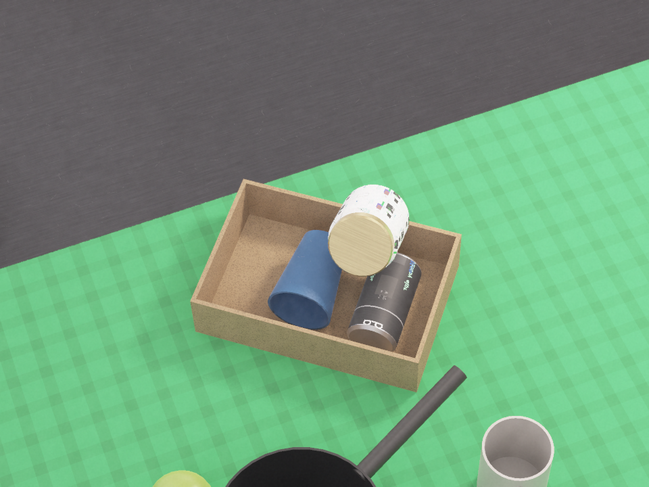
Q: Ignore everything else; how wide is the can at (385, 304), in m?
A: 0.06 m
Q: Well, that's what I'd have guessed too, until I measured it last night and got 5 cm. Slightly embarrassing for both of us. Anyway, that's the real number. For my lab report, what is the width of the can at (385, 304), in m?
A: 0.05 m
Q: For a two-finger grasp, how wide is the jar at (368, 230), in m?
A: 0.07 m
